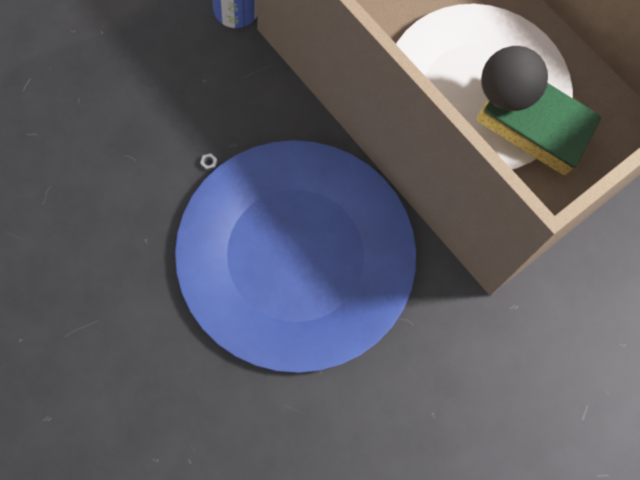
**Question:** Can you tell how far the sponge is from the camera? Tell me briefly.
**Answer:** I'd say 964 millimeters.

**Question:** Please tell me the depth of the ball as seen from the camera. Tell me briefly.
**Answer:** 905 millimeters.

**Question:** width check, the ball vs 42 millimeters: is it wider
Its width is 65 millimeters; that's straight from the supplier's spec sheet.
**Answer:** Yes.

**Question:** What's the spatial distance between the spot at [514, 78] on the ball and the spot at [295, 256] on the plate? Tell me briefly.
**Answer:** I get 287 millimeters.

